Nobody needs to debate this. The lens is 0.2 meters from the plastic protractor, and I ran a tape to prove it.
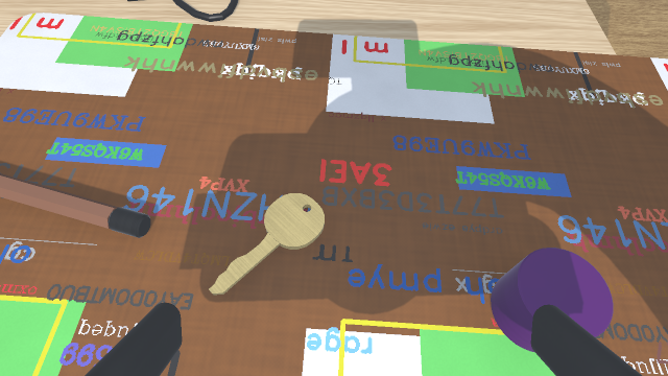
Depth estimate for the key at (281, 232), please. 0.179 meters
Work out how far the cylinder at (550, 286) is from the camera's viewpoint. 0.145 meters
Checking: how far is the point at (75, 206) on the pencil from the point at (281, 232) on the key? 0.09 meters
